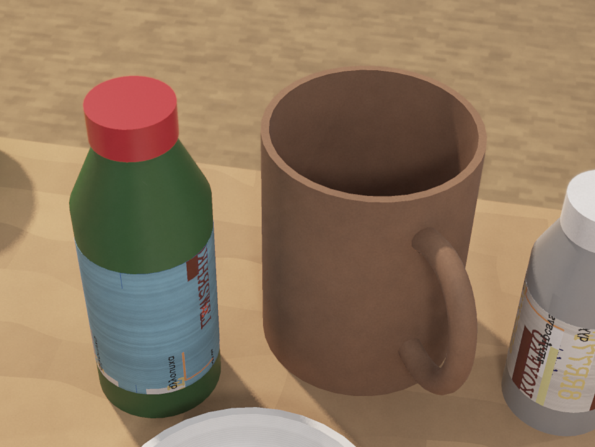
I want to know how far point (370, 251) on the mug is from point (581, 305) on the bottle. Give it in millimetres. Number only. 75
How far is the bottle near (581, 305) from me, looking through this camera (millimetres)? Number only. 355
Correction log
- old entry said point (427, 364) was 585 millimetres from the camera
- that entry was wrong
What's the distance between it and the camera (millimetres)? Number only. 390
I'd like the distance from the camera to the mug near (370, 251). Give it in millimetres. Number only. 362
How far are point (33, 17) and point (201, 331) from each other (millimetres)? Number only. 1939
